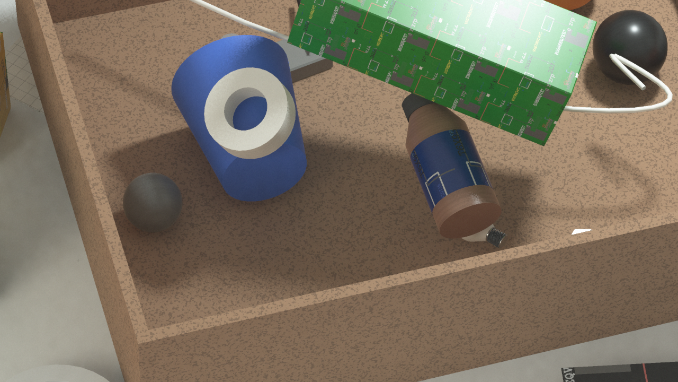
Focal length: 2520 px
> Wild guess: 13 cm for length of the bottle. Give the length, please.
11 cm
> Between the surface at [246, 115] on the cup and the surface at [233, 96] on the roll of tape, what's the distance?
2 cm
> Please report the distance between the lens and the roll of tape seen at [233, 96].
177 cm
